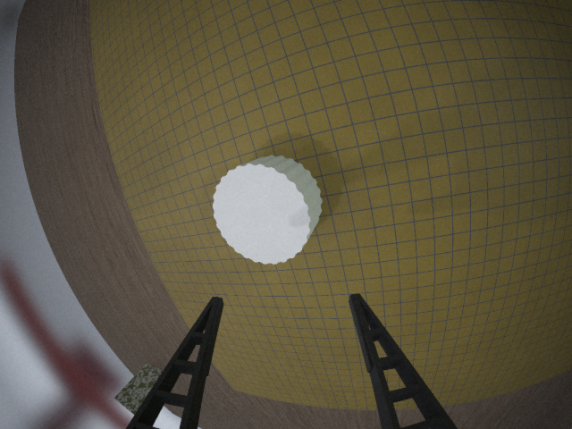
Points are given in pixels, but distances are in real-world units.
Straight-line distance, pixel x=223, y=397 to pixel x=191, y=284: 98in.
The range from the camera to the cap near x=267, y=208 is 4.8in.
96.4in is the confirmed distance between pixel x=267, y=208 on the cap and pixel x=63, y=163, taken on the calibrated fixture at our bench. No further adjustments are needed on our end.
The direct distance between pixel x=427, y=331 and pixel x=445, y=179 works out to 4.6in.
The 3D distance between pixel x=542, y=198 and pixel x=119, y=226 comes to 71.8in.
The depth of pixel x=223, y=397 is 75.9in.
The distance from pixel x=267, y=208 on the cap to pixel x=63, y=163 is 96.4in.
